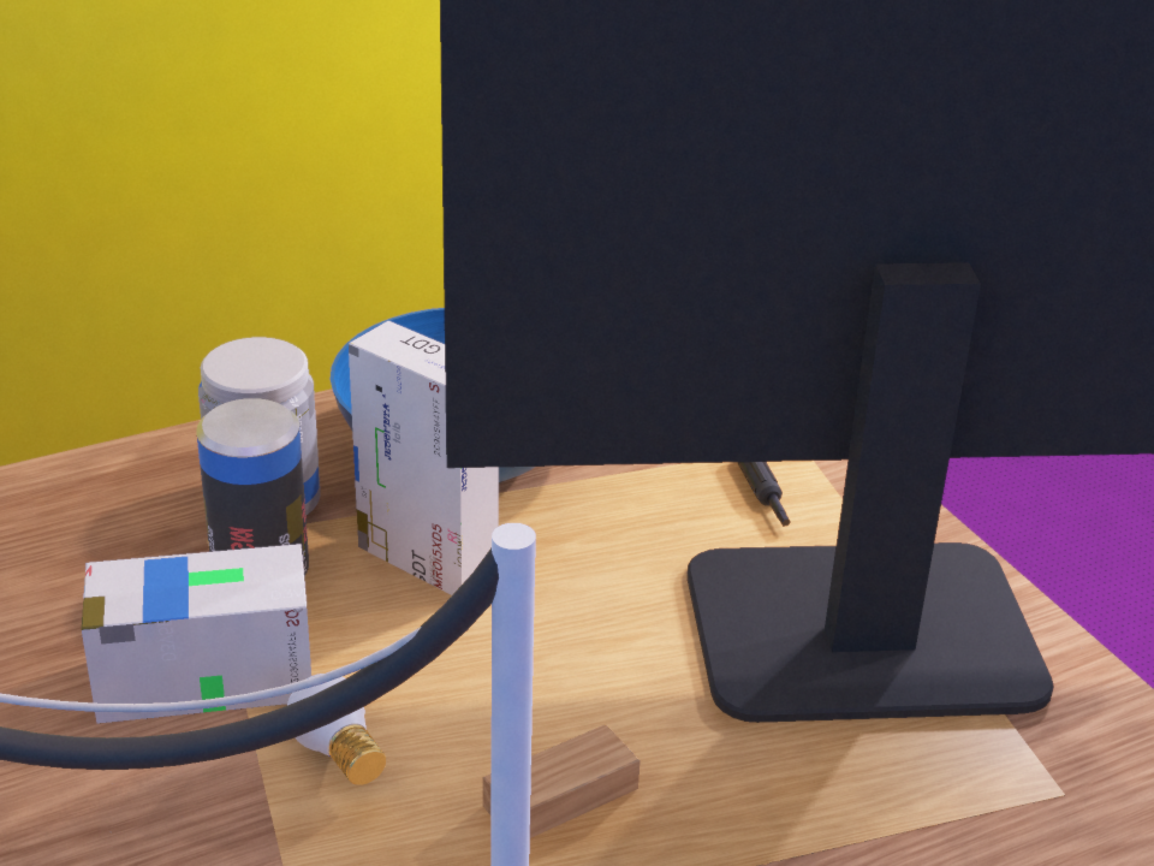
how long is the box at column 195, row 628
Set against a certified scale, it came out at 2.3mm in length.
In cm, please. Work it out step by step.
2.3mm can't be right, so I'll go by the picture.
Distance ≈ 103.9 cm
Edges: (83, 636), (307, 617)
Size in the image = √((307 − 83)² + (636 − 617)²) = 225 px
Focal length ≈ 1740 px
Physical size = distance × size in the image / focal length = 103.9 × 225 / 1740 = 13.4 cm
